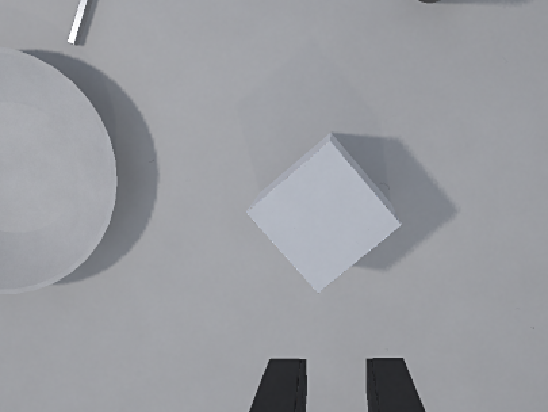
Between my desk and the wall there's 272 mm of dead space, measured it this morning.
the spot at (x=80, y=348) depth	371 mm
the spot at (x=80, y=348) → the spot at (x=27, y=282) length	59 mm
